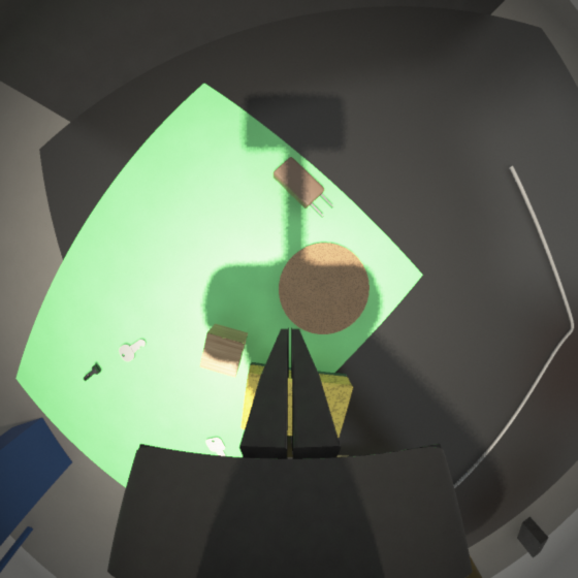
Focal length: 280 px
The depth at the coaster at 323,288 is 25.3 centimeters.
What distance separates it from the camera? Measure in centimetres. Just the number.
25.3
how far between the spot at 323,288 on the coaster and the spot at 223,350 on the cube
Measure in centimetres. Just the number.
10.5
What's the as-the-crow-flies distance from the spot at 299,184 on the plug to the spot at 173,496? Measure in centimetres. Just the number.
23
